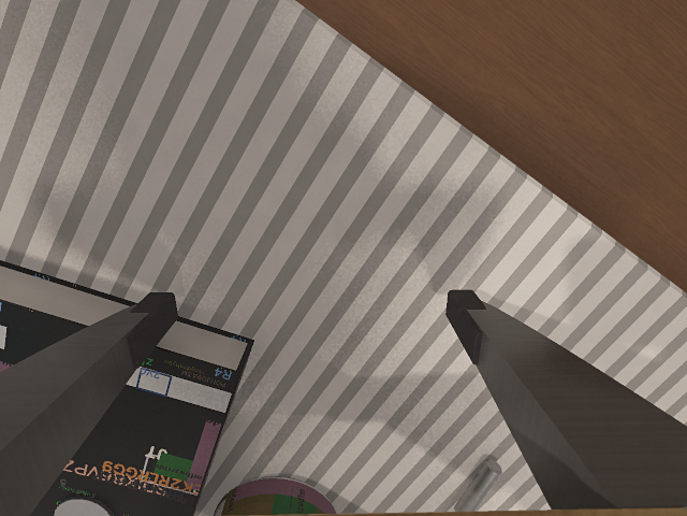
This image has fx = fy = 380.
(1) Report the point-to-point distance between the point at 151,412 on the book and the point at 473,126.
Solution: They're about 0.808 m apart.
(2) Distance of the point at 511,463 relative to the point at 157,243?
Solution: About 0.202 m apart.
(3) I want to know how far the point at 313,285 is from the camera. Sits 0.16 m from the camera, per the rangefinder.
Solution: That's given as 0.16 m.
